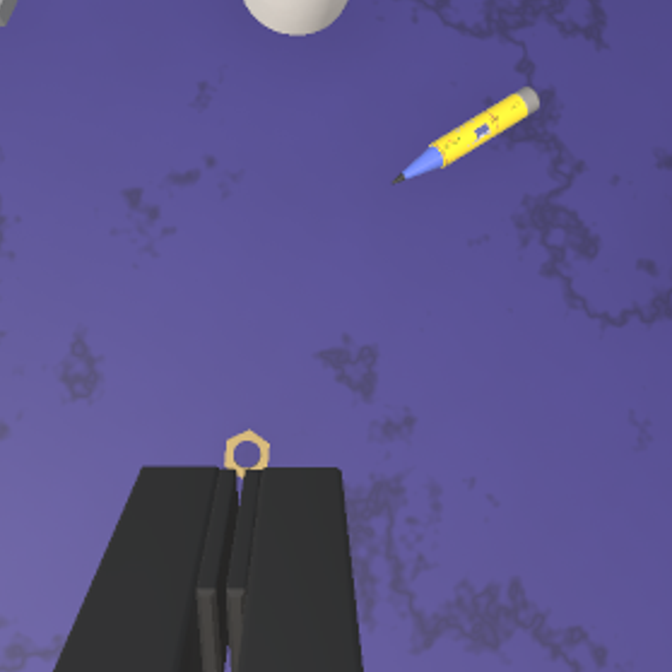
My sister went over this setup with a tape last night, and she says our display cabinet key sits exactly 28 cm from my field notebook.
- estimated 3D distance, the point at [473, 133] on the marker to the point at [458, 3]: 8 cm
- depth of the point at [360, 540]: 36 cm
